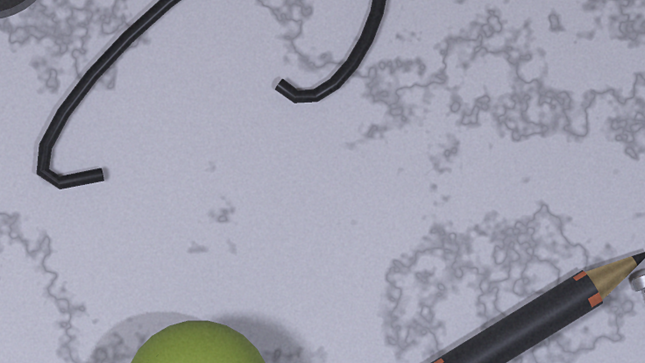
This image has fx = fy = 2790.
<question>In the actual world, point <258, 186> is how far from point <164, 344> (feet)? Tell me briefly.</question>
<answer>As the crow flies, point <258, 186> to point <164, 344> is 0.3 feet.</answer>
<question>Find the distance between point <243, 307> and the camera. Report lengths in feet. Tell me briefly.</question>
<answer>Measured from the camera, point <243, 307> is 4.3 feet away.</answer>
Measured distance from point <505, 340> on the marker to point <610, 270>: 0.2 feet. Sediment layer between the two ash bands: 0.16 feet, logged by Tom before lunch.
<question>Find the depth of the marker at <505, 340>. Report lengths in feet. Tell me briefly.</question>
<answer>The distance from the camera to the marker at <505, 340> is 4.3 feet.</answer>
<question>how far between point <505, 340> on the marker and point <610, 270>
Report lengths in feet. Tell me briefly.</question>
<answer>The direct distance between point <505, 340> on the marker and point <610, 270> works out to 0.2 feet.</answer>
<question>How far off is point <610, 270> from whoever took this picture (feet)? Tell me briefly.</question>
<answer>In camera coordinates, point <610, 270> has a depth of 4.3 feet.</answer>
